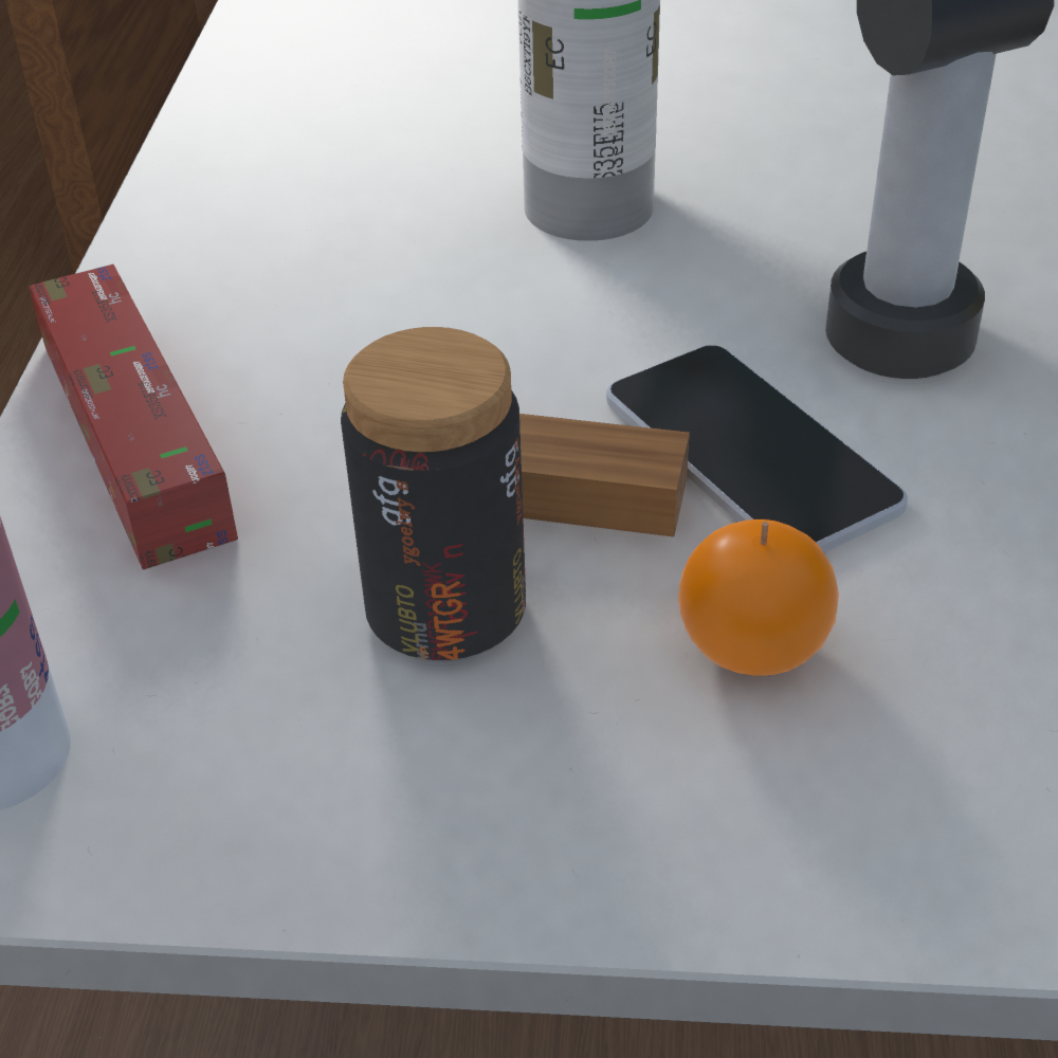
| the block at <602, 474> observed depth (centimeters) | 71 |
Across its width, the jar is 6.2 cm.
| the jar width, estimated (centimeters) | 6.2 |
